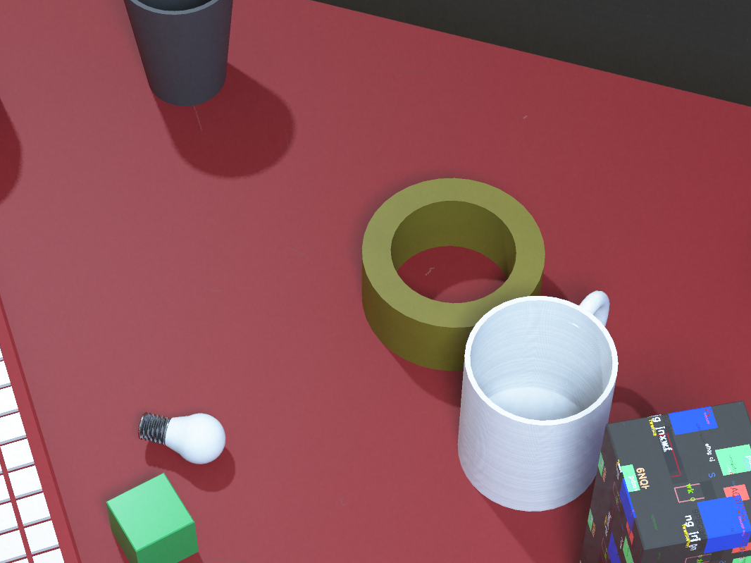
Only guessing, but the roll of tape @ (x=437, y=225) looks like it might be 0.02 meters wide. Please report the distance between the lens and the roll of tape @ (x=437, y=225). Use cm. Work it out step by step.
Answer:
Actual size ≈ 11.9 cm
Edges: (375, 333), (514, 198)
Size in pixels = √((514 - 375)² + (333 - 198)²) = 194 px
Focal length ≈ 2170 px
Distance from the camera = focal length · actual size / size in pixels = 2170 · 11.9 / 194 = 133.1 cm
